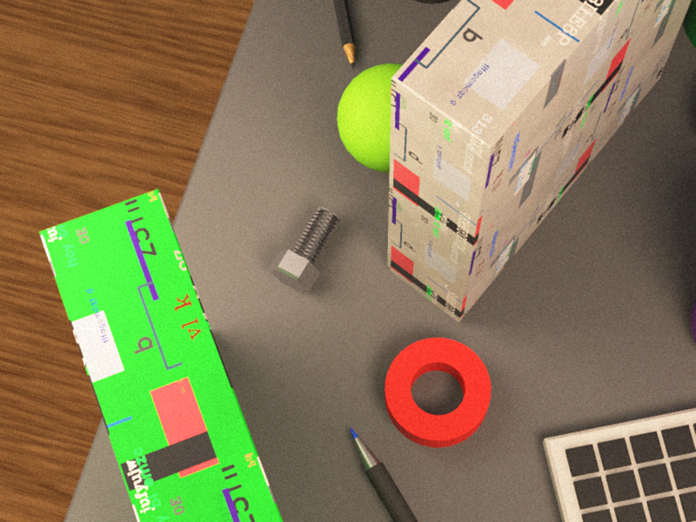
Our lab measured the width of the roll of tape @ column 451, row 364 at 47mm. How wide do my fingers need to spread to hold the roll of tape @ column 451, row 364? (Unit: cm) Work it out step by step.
True size = 4.7 cm (from the question)
So the width is 4.7 cm.
